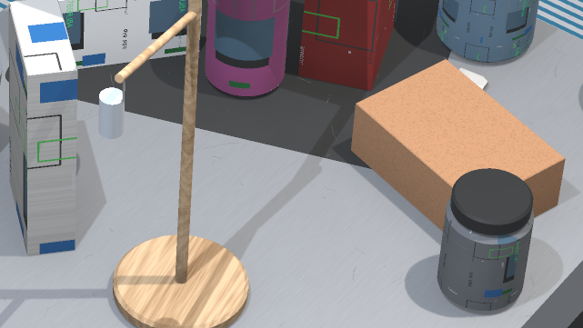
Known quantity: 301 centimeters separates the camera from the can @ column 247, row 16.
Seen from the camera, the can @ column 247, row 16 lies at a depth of 301 centimeters.
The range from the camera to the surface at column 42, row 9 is 281 centimeters.
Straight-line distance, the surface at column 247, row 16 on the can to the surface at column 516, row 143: 30 centimeters.
